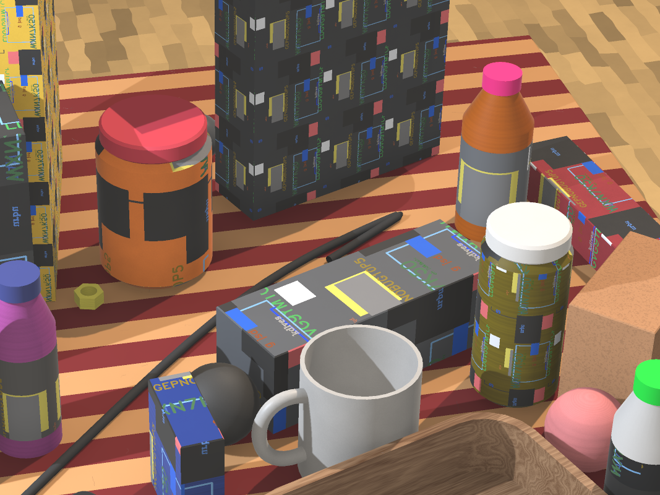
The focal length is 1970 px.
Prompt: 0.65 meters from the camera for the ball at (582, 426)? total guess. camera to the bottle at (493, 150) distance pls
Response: 1.5 meters

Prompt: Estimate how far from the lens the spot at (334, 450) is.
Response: 1.27 meters

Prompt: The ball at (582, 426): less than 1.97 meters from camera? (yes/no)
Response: Yes

